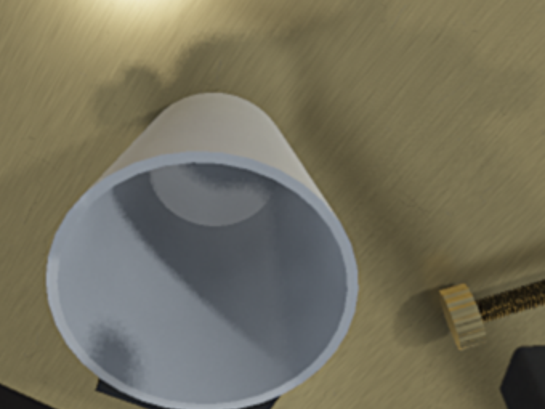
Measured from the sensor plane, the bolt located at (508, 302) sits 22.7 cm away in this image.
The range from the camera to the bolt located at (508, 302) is 22.7 cm.
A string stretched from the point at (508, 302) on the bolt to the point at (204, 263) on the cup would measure 11.2 cm.
